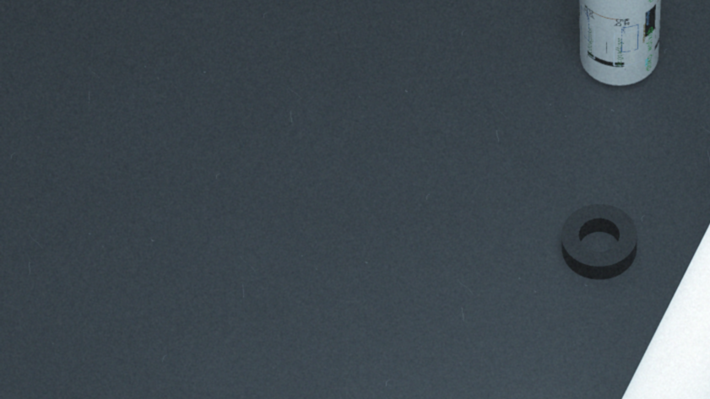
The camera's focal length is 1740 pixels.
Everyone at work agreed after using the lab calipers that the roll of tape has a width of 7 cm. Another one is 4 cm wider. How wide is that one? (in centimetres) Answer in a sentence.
That would be 11 cm.
